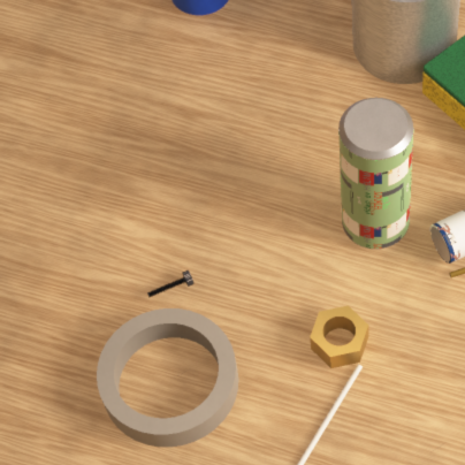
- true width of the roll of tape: 9.9 cm
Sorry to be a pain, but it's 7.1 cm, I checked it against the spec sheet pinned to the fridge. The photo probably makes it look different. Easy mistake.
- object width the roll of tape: 7.1 cm
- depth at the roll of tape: 76.4 cm
